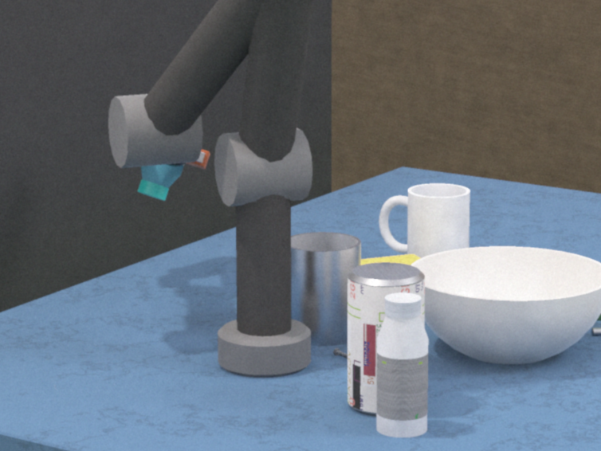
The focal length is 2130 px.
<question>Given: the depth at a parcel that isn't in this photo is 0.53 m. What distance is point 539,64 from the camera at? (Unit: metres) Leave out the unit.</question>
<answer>5.47</answer>
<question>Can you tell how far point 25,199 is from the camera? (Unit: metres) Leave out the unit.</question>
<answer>2.33</answer>
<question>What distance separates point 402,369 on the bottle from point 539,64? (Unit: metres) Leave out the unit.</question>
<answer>3.78</answer>
